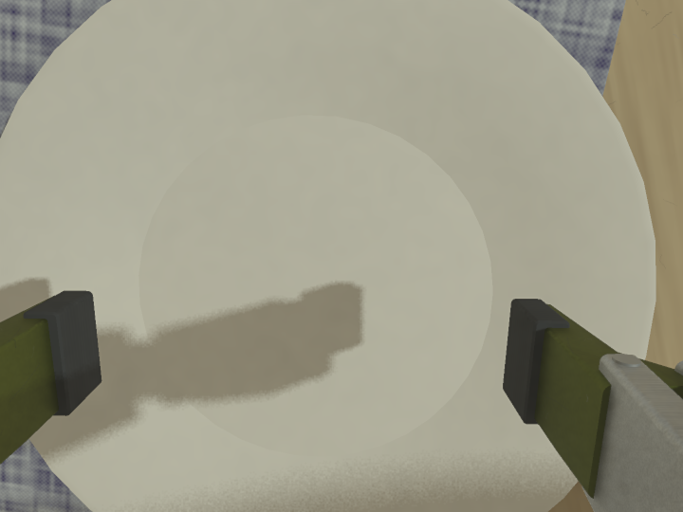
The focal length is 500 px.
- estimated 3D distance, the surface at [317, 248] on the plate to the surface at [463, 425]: 9.2 cm
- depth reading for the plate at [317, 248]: 19.1 cm
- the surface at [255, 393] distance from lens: 20.5 cm
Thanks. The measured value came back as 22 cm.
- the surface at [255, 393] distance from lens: 22 cm
